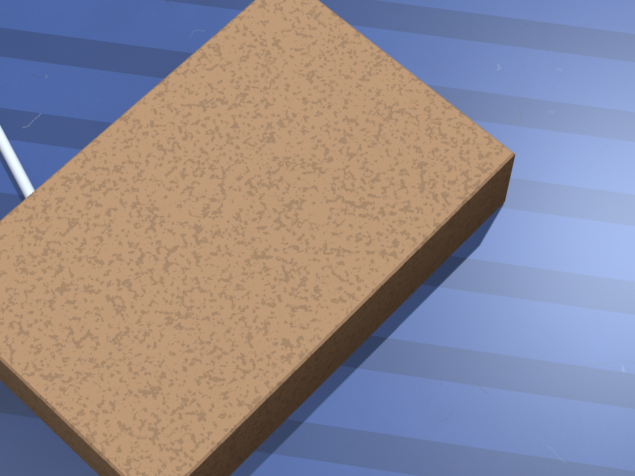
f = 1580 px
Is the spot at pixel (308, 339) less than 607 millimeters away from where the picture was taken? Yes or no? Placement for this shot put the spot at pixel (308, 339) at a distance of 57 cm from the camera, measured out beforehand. yes
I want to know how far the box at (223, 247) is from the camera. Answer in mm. 586
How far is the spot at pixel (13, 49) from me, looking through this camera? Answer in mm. 674
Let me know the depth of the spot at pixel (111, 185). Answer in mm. 598
